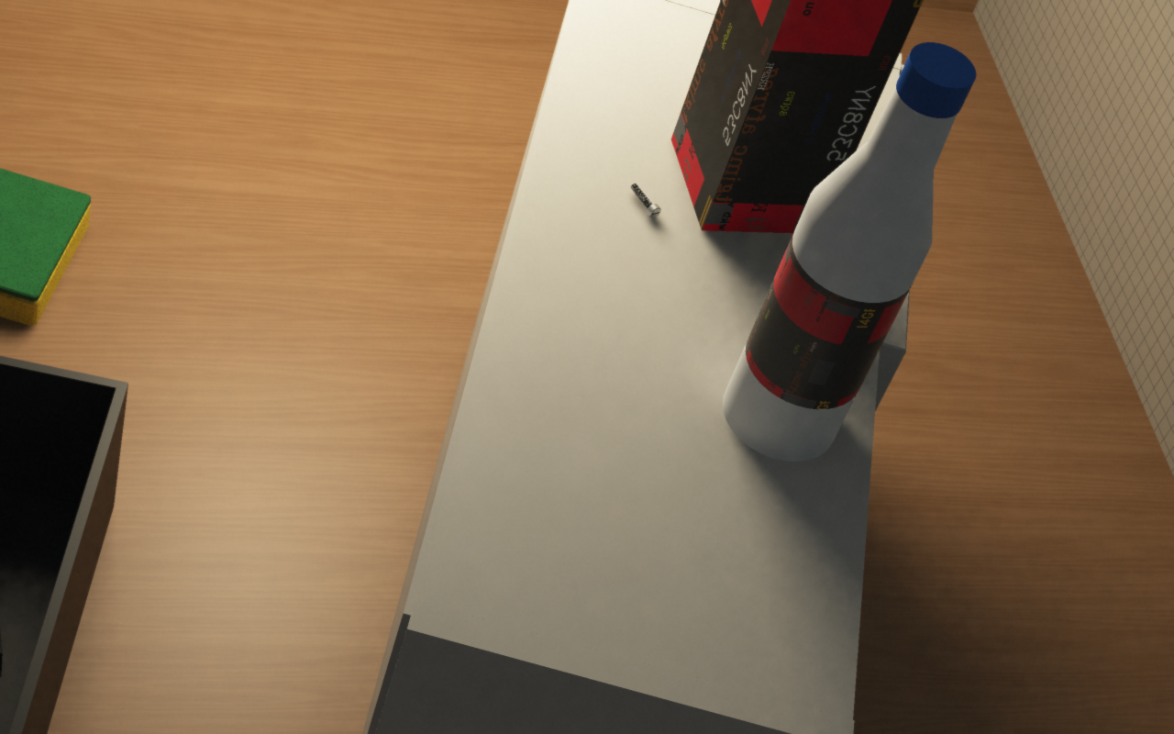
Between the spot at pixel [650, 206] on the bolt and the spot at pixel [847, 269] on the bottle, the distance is 0.21 m.
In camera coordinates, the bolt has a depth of 1.12 m.
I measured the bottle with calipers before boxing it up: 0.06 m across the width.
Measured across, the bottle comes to 0.06 m.
